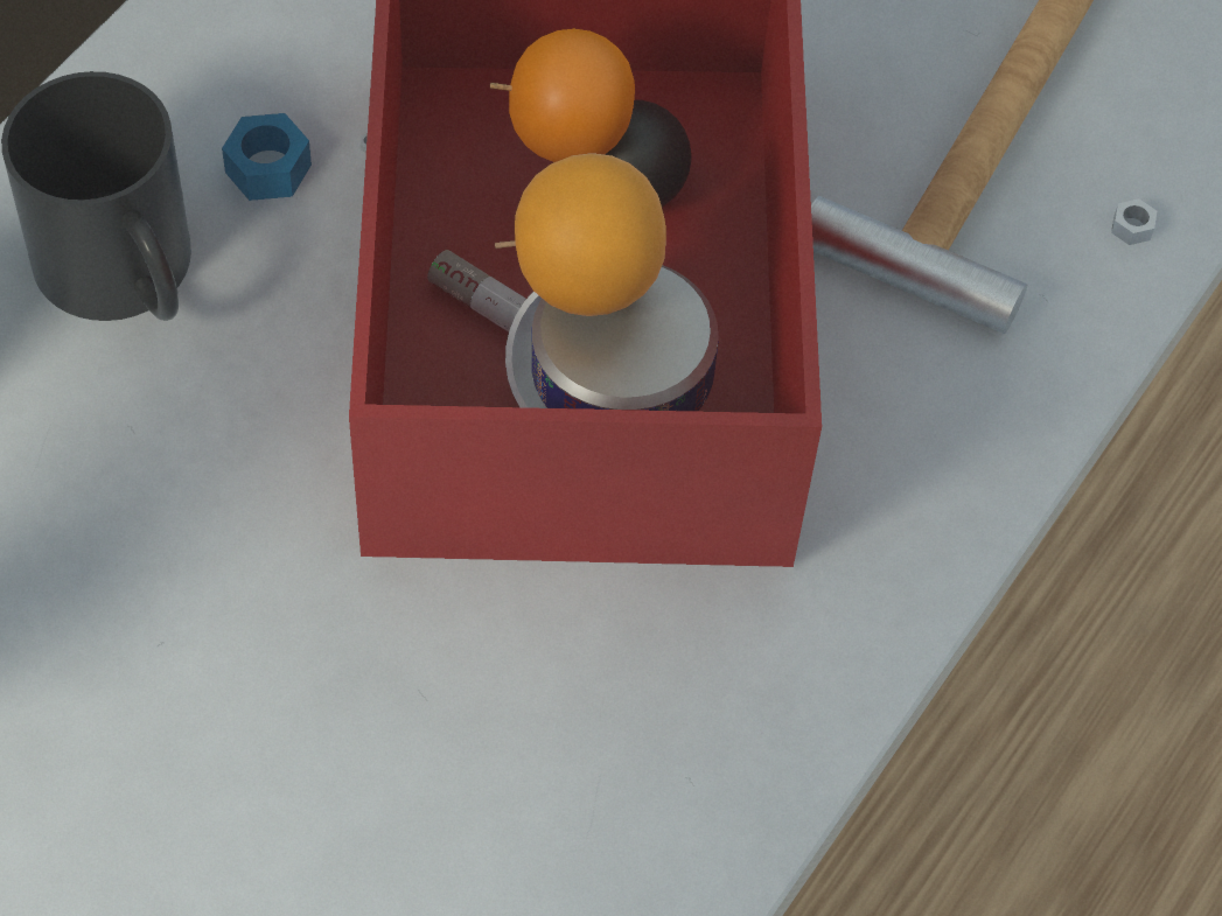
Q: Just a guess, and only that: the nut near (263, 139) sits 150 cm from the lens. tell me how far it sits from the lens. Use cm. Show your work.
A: Real size ≈ 4.4 cm
Endpoints: (223, 160), (310, 152)
Size in pixels = √((310 - 223)² + (160 - 152)²) = 87 px
Focal length ≈ 2570 px
Distance from the camera = focal length · real size / size in pixels = 2570 · 4.4 / 87 = 130.0 cm
